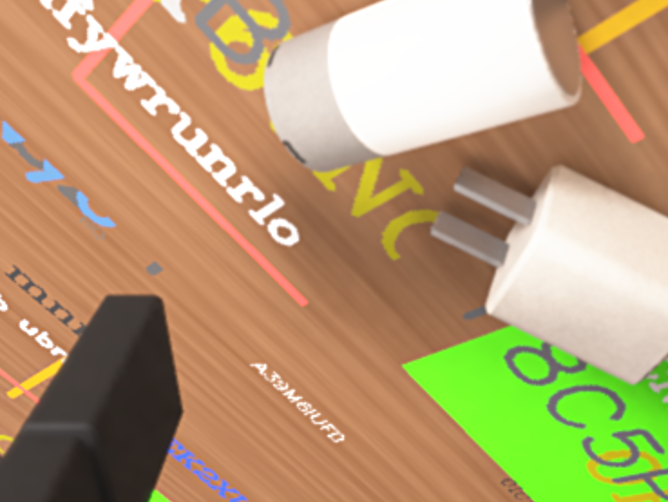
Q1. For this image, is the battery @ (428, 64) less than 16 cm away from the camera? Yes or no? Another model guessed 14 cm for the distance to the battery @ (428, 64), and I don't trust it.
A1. yes

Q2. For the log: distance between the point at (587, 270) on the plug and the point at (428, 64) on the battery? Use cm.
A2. 5

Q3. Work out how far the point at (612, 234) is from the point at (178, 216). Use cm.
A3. 11

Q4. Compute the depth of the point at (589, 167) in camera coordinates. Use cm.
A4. 13

